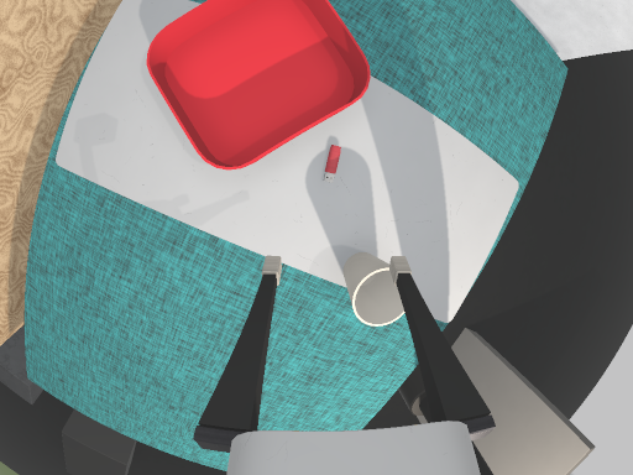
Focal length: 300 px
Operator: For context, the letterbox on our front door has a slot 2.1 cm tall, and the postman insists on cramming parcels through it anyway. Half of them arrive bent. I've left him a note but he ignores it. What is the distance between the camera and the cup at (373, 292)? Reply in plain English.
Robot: The range from the camera to the cup at (373, 292) is 40.4 cm.
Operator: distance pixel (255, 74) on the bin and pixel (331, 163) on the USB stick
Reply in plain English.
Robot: The vector from pixel (255, 74) on the bin to pixel (331, 163) on the USB stick has a length of 15.1 cm.
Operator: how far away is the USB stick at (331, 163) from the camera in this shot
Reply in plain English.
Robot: The camera depth at the USB stick at (331, 163) is 36.7 cm.
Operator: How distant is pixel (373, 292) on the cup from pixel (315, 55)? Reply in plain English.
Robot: In the real scene, pixel (373, 292) on the cup and pixel (315, 55) are separated by 32.8 cm, point to point.
